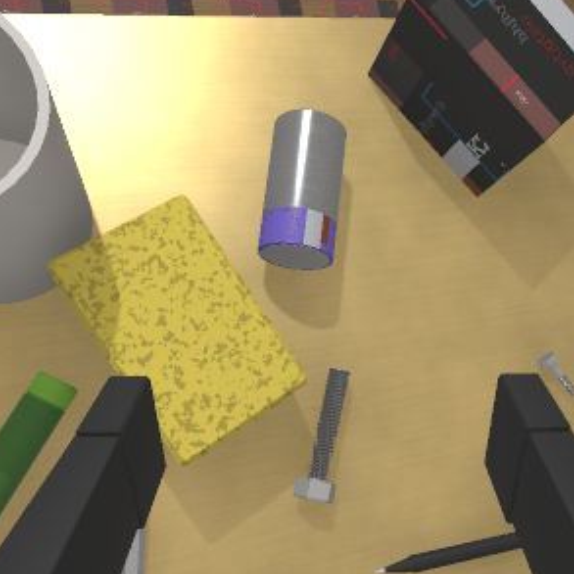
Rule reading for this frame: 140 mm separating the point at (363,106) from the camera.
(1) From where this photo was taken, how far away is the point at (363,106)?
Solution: The point at (363,106) sits 140 mm from the camera.
